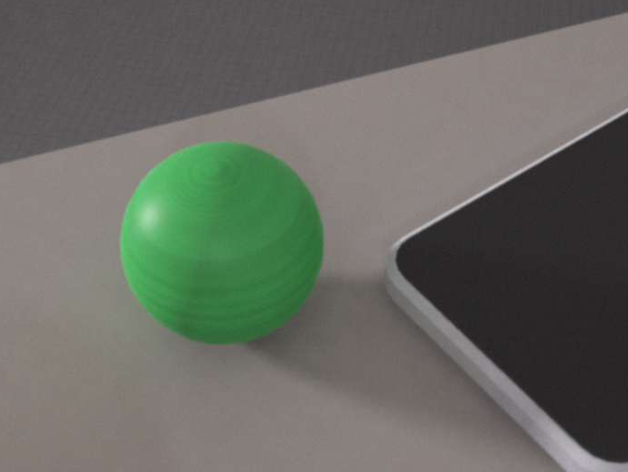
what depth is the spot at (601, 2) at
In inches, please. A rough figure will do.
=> about 82 inches
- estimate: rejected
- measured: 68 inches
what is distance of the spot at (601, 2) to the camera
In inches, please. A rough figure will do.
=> 68 inches
